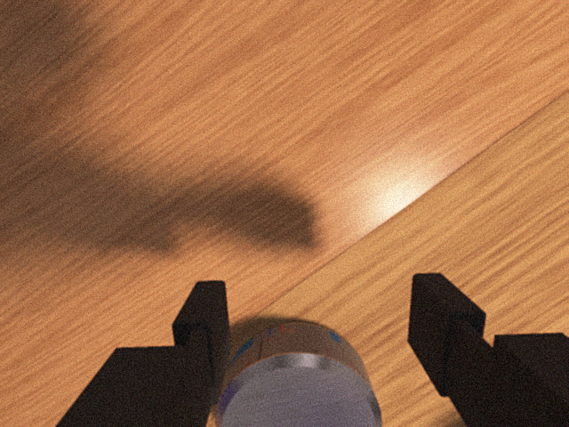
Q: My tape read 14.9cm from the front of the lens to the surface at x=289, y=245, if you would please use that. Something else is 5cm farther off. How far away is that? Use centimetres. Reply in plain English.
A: It works out to 19.9cm.
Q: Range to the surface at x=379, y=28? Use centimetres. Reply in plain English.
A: The distance between the lens and the surface at x=379, y=28 is 13cm.
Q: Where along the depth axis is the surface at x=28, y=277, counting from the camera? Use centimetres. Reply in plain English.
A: The range from the camera to the surface at x=28, y=277 is 15.4cm.
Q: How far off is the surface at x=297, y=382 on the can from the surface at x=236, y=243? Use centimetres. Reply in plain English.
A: Straight-line distance, the surface at x=297, y=382 on the can to the surface at x=236, y=243: 6.6cm.
